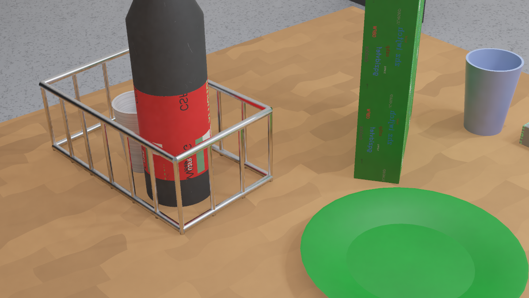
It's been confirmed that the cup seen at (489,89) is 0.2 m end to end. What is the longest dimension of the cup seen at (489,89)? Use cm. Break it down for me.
True size ≈ 20.0 cm (given)
No estimate is needed, so the answer is 20.0 cm.
